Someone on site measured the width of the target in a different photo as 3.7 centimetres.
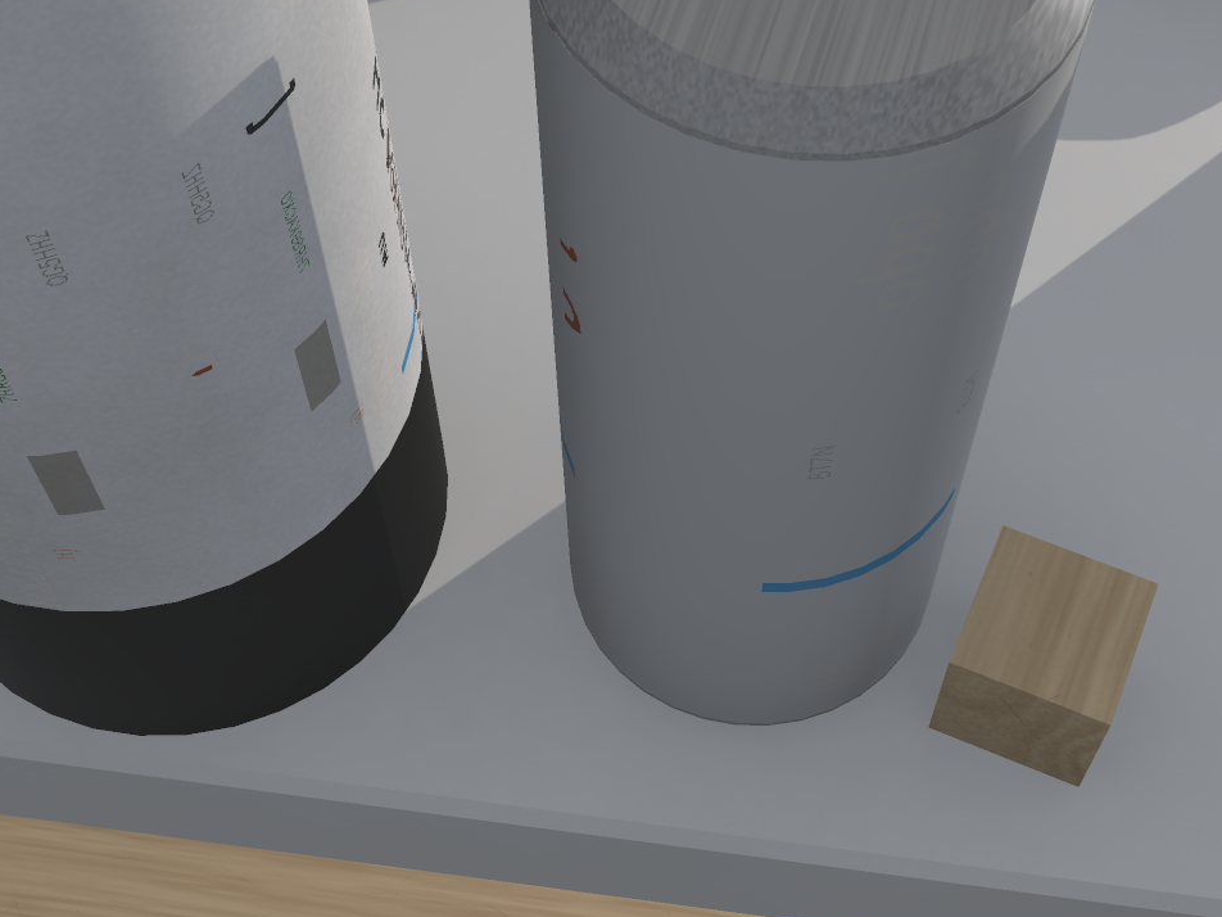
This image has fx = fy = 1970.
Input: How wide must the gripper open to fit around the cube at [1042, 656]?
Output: About 2.2 centimetres
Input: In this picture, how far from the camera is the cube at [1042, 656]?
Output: About 26.2 centimetres
